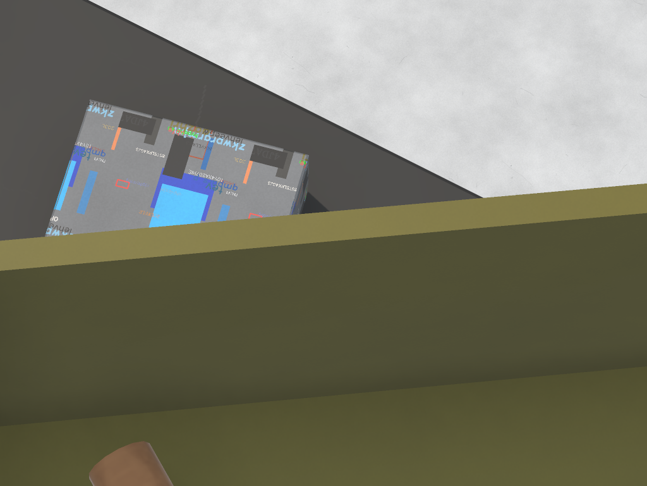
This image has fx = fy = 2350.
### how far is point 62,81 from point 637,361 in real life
roughly 0.249 m

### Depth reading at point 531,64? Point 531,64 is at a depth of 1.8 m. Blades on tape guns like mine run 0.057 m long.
1.8 m

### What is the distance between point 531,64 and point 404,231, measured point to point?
roughly 1.109 m

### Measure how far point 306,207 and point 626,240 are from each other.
roughly 0.186 m

